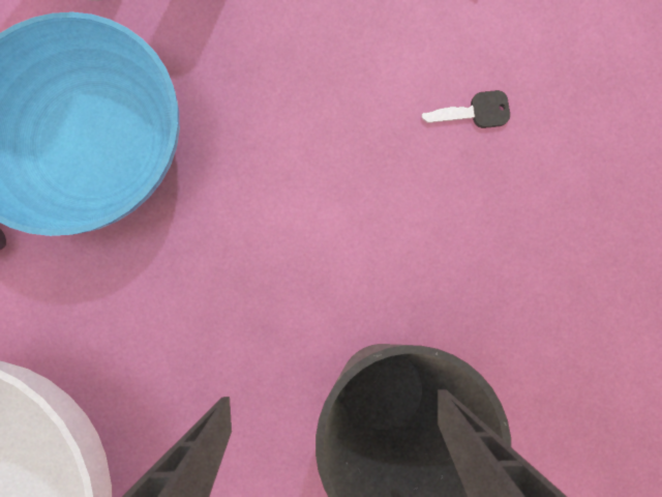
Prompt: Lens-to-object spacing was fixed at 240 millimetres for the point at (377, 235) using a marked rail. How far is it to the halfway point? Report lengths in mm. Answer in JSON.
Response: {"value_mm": 120}

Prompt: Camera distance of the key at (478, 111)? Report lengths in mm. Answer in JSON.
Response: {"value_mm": 244}

